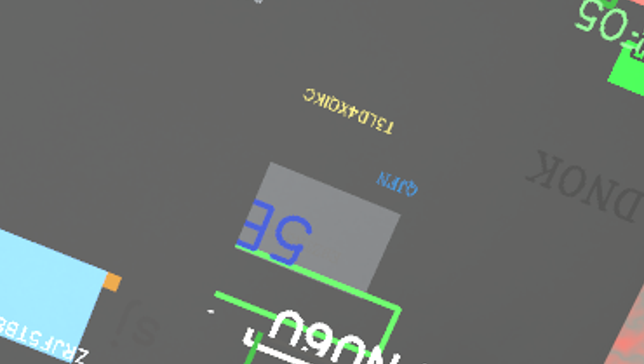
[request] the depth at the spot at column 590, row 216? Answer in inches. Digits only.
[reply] 5.3
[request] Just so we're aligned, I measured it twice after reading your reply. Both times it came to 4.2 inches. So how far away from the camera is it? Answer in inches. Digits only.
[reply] 4.2
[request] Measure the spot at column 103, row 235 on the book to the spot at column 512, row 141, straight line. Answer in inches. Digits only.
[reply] 2
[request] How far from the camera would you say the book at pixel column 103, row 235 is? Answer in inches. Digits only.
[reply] 3.8
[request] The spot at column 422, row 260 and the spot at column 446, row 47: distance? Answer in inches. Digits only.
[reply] 1
